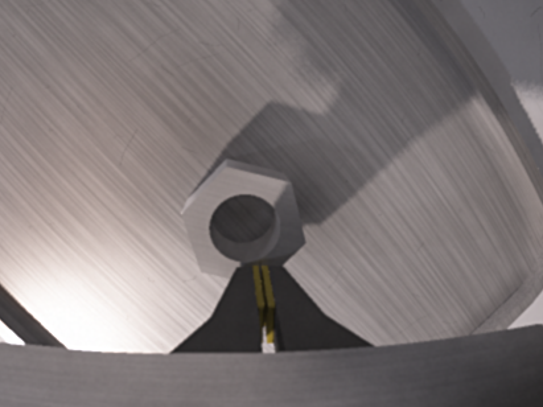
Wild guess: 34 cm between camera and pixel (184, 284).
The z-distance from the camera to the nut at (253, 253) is 15 cm.
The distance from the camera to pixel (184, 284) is 16 cm.
